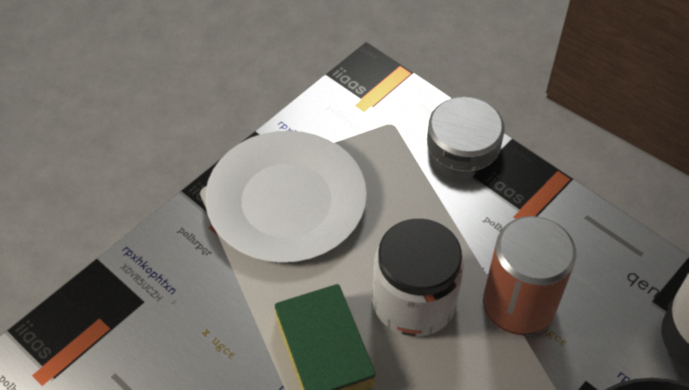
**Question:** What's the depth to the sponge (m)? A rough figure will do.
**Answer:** 0.92

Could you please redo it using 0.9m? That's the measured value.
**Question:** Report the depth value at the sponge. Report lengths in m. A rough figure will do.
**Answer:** 0.9

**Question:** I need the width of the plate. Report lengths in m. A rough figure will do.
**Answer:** 0.17

